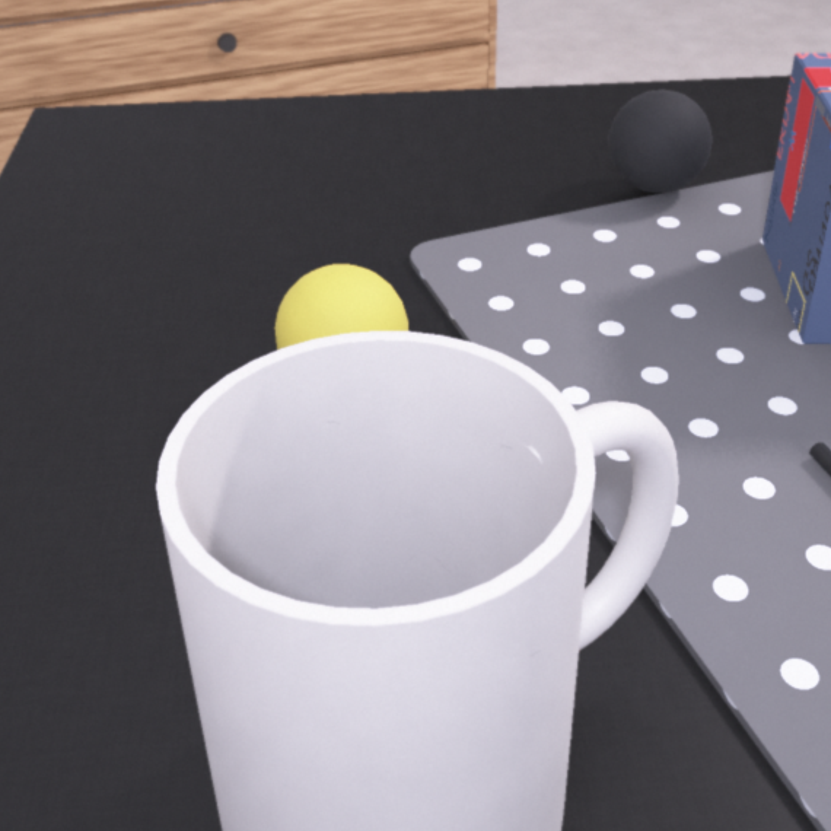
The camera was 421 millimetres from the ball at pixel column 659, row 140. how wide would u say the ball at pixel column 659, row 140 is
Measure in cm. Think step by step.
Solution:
Distance ≈ 42.1 cm (given)
Opposite edges: (608, 141), (712, 141)
Span in pixels = 712 - 608 = 104 px
Focal length ≈ 1120 px
Real span = distance * span in pixels / focal length = 42.1 * 104 / 1120 = 3.9 cm
